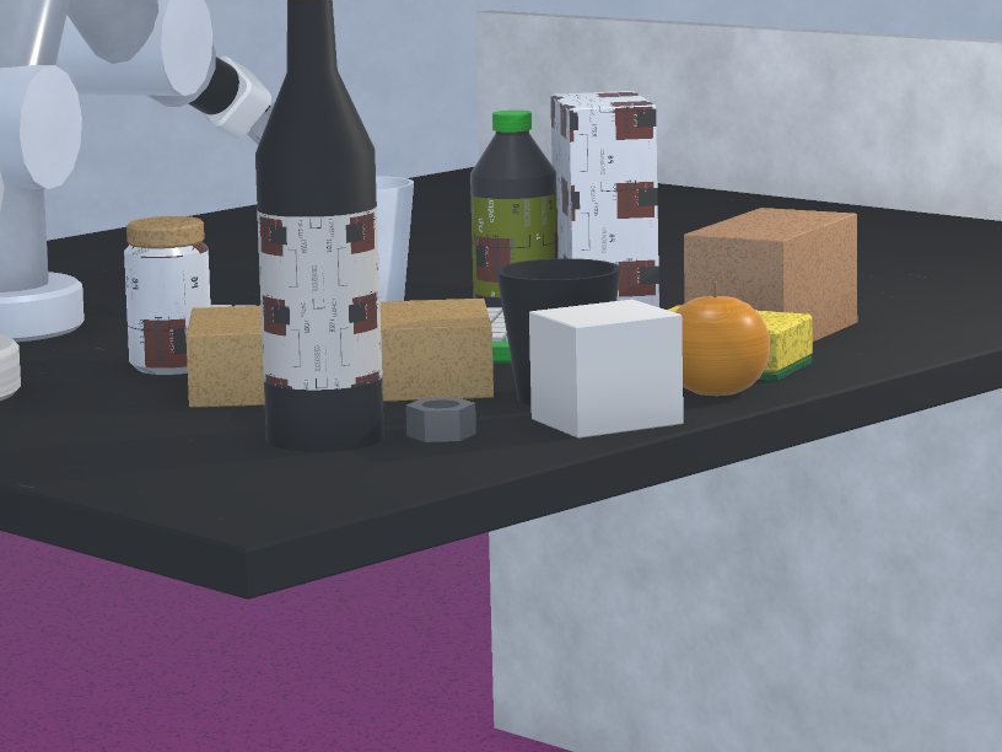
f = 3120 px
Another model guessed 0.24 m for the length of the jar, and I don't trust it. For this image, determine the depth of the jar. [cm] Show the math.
Actual size ≈ 11.2 cm
Edge pixels: (164, 216), (171, 373)
Apparent size = √((171 - 164)² + (373 - 216)²) = 157 px
Distance = focal length · actual size / apparent size = 3120 · 11.2 / 157 = 222.6 cm
